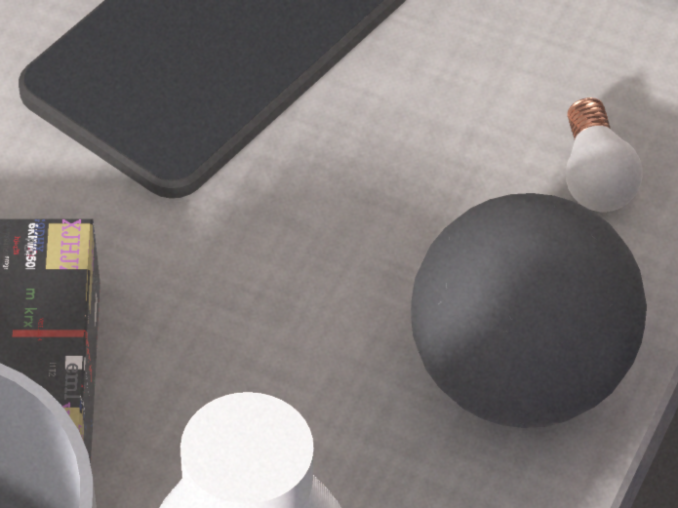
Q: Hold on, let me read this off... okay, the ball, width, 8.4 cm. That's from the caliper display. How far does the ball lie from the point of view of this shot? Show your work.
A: True size ≈ 8.4 cm (from the question)
Edge pixels: (434, 381), (622, 240)
Apparent size = √((622 - 434)² + (381 - 240)²) = 235 px
Focal length ≈ 2480 px
Distance = focal length × true size / apparent size = 2480 × 8.4 / 235 = 88.6 cm
